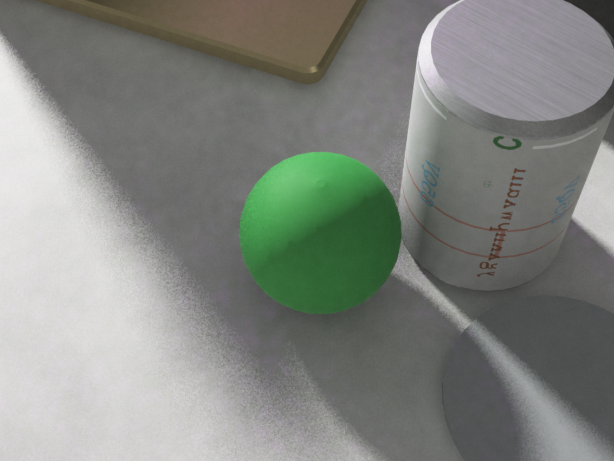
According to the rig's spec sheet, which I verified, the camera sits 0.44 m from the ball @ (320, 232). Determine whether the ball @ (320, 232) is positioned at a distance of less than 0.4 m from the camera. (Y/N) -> N
